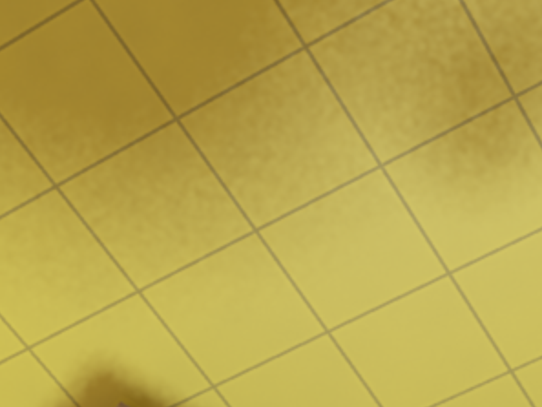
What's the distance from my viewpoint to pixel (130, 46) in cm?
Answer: 17.5 cm
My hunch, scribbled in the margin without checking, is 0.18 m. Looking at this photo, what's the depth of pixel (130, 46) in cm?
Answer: 17.5 cm
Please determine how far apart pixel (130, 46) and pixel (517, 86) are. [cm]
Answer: 5.9 cm
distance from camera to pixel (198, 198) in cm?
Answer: 18.8 cm
